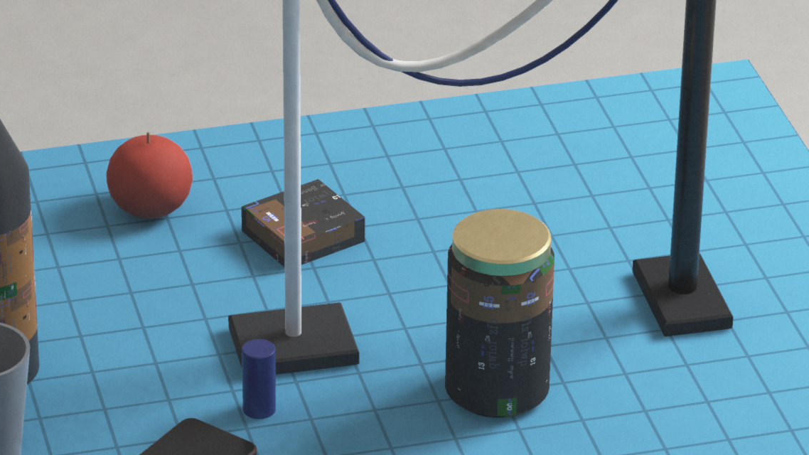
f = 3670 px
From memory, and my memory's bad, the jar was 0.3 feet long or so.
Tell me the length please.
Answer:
~0.5 feet
